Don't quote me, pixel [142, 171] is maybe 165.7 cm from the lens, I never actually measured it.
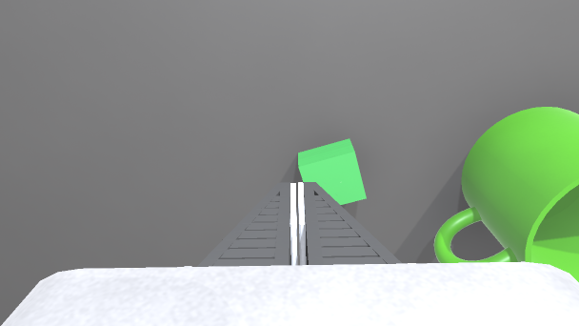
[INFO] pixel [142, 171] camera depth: 26.1 cm
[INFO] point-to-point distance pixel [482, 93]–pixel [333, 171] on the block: 10.5 cm
